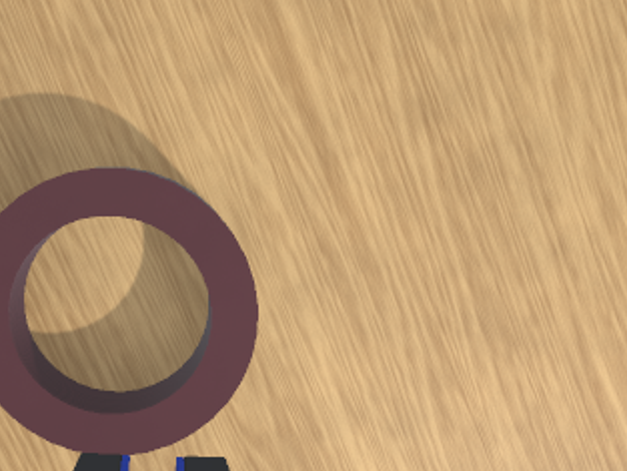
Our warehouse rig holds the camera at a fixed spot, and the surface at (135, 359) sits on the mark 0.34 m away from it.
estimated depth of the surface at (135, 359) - 0.34 m.
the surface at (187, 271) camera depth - 0.34 m.
